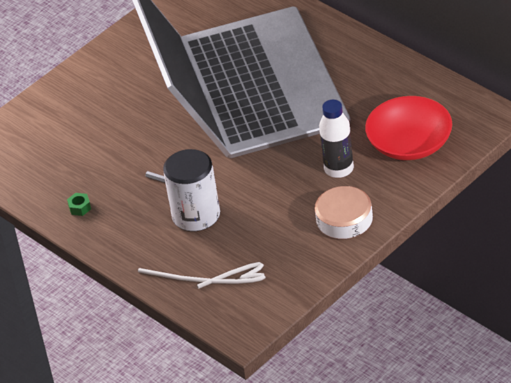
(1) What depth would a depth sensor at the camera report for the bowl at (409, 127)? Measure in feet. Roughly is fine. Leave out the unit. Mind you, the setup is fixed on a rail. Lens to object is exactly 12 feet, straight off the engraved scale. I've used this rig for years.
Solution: 12
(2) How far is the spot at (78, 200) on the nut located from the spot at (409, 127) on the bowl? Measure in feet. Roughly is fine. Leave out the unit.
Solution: 2
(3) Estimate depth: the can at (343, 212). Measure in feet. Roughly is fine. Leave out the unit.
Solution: 11
